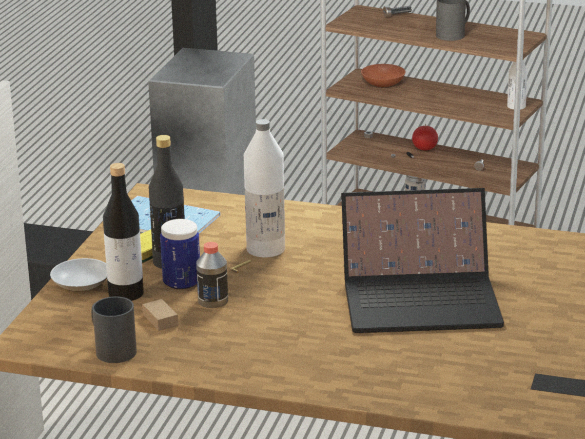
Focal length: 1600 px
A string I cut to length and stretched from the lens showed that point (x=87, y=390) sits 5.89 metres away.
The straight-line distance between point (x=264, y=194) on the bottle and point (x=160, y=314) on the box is 0.51 metres.
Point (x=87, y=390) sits 5.89 metres from the camera.
